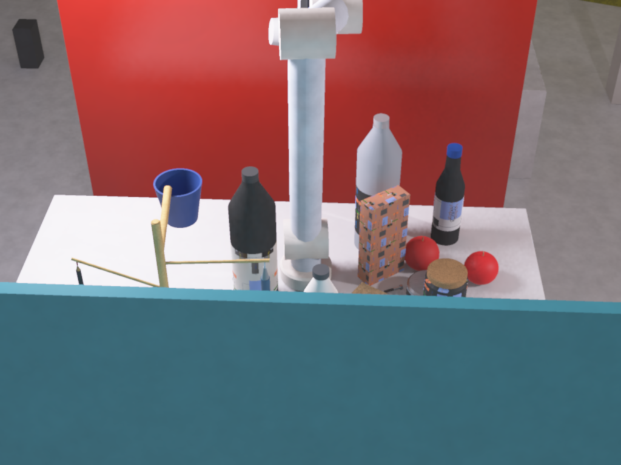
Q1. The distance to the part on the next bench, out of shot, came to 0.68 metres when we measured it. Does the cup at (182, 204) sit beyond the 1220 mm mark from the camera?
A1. Yes.

